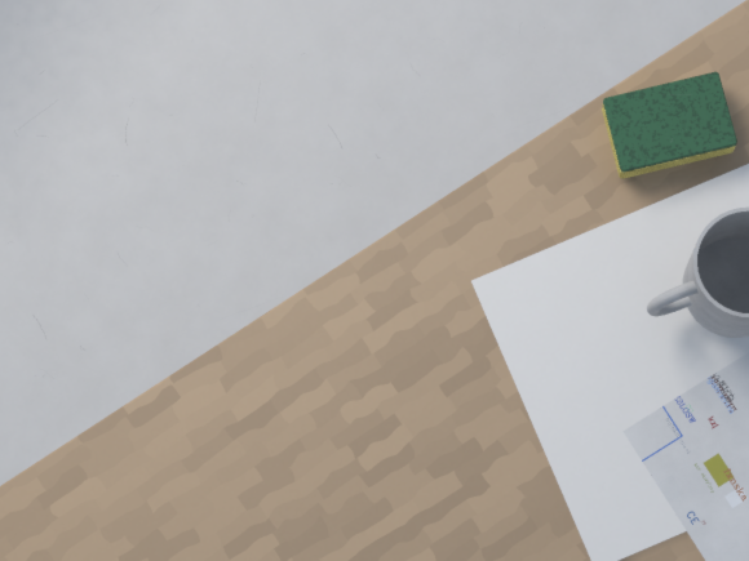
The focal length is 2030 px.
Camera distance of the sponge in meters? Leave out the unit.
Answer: 1.6
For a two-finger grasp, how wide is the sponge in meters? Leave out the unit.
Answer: 0.06
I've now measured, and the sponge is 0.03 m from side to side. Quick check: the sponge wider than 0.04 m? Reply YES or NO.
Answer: NO
